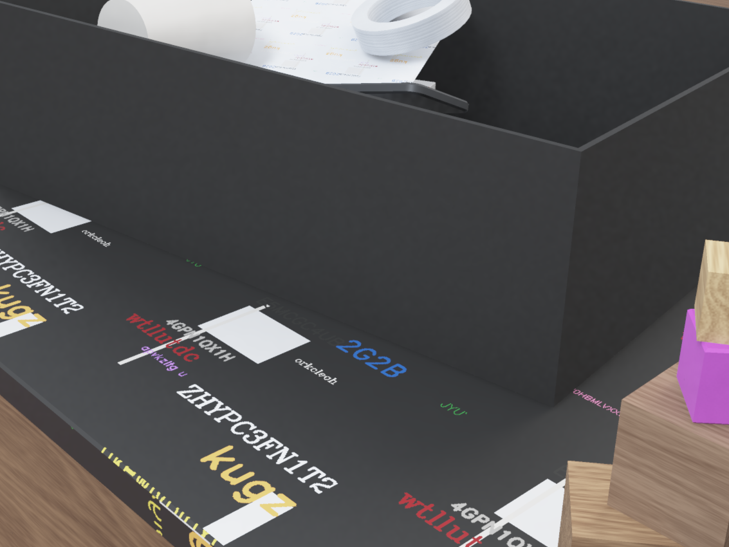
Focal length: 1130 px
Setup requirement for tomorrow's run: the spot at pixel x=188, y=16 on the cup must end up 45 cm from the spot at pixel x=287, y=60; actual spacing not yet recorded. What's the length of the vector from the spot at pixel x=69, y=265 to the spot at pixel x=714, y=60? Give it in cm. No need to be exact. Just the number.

57

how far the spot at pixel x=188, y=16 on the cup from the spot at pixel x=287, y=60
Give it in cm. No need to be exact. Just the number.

12

